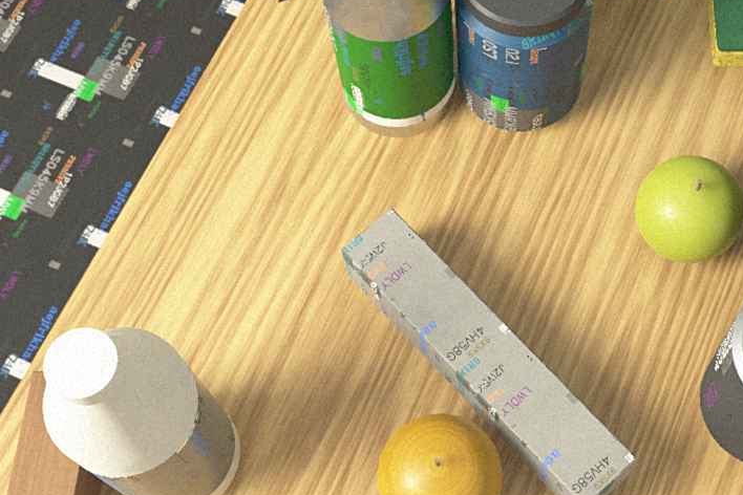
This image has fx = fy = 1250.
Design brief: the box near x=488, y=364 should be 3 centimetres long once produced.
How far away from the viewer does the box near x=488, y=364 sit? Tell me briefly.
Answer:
Roughly 66 centimetres from the viewpoint.
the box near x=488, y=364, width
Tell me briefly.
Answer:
The box near x=488, y=364: about 4 centimetres.
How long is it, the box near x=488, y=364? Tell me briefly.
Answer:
Roughly 19 centimetres at its longest.
